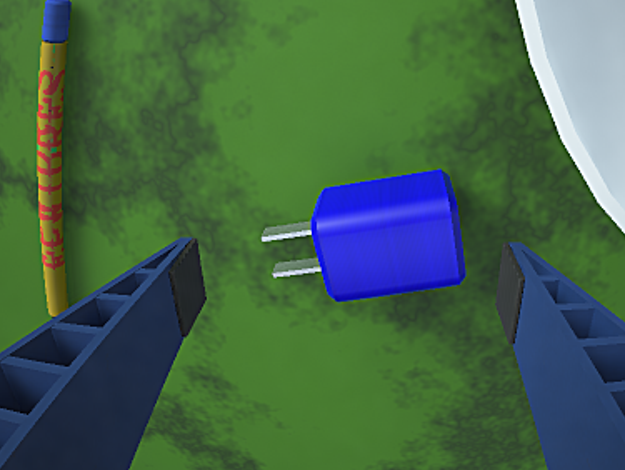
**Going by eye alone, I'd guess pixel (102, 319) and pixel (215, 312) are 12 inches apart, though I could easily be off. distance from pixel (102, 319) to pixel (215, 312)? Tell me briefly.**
Just about 3.9 inches.

